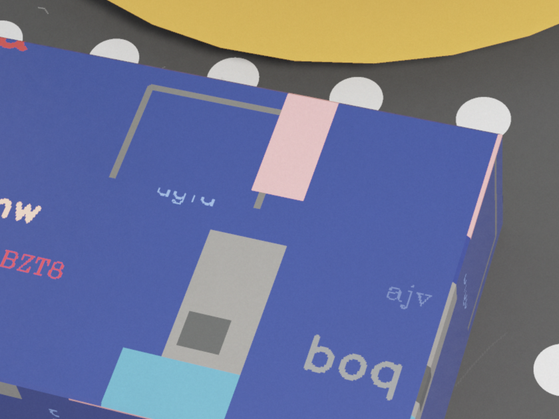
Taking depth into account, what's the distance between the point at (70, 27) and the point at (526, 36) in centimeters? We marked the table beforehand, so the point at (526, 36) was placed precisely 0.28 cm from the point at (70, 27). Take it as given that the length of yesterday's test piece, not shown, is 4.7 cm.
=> That 0.28 cm doesn't fit this picture. I'd estimate 12.2 cm.
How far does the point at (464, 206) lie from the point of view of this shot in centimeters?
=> approx. 42.8 cm
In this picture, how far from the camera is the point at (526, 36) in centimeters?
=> approx. 48 cm
